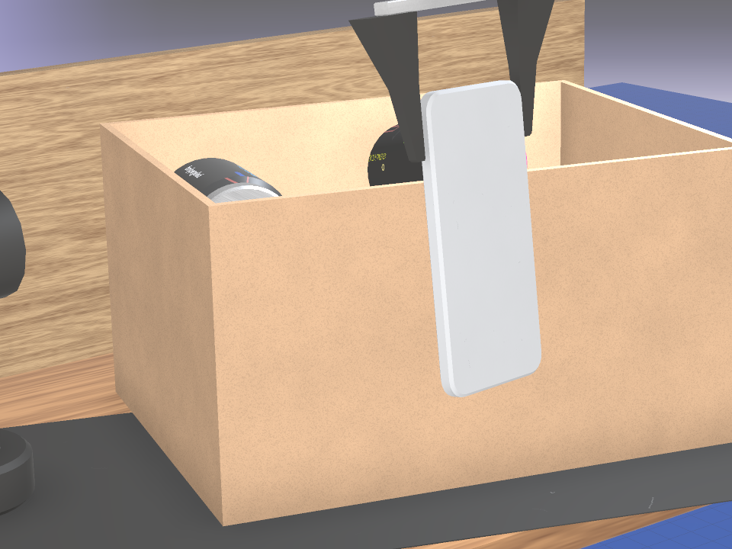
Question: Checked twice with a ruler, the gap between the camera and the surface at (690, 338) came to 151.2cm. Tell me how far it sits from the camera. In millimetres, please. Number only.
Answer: 1512

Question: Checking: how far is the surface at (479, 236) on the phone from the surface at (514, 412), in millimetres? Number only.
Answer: 499

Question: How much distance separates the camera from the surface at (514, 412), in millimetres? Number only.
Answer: 1472

